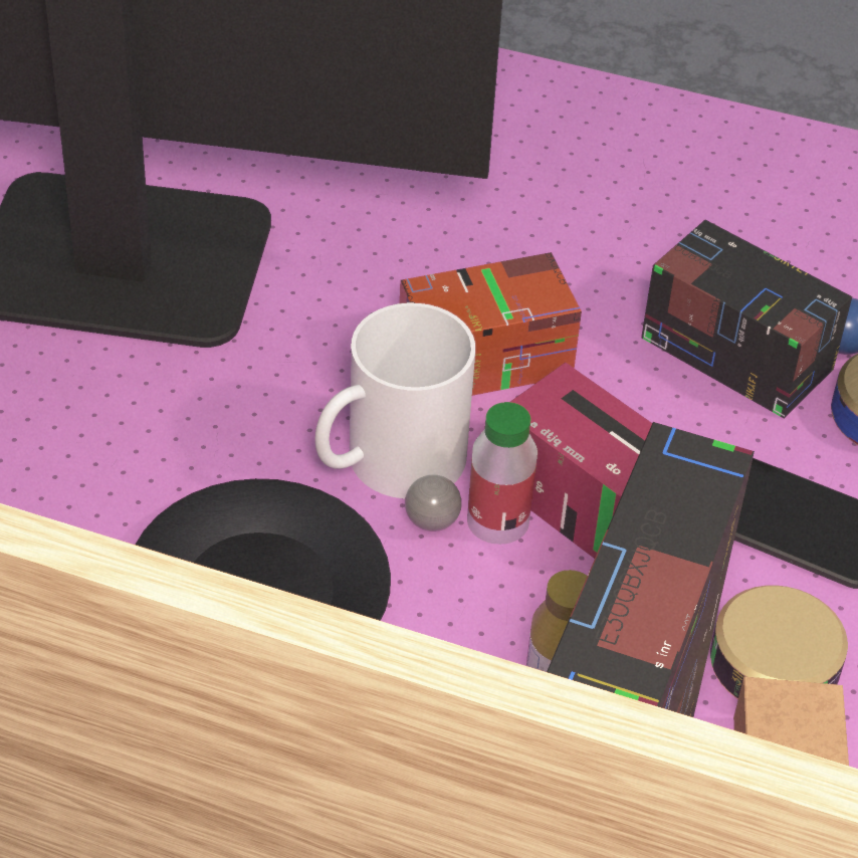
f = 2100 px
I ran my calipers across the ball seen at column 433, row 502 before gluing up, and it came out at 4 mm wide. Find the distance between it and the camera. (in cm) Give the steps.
4 mm can't be right, so I'll go by the picture.
True span ≈ 3.9 cm
Opposite edges: (405, 502), (461, 502)
Apparent span = 461 - 405 = 56 px
Distance from the camera = focal length · true span / apparent span = 2100 · 3.9 / 56 = 146.2 cm
